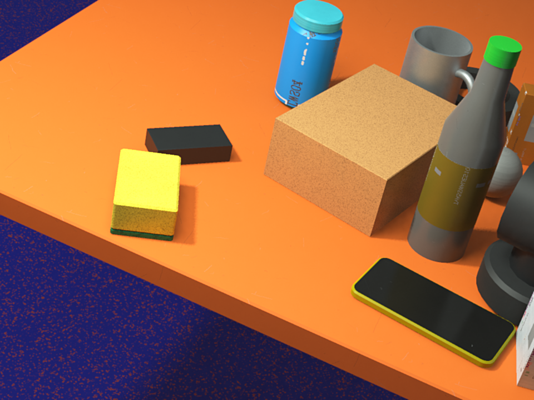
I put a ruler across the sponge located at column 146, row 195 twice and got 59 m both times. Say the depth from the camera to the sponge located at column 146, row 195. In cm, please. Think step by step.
59 m can't be right, so I'll go by the picture.
Physical size ≈ 5.9 cm
Opposite edges: (115, 191), (178, 199)
Size in pixels = √((178 − 115)² + (199 − 191)²) = 64 px
Focal length ≈ 1090 px
Distance = focal length × physical size ÷ size in pixels = 1090 × 5.9 ÷ 64 = 100.5 cm
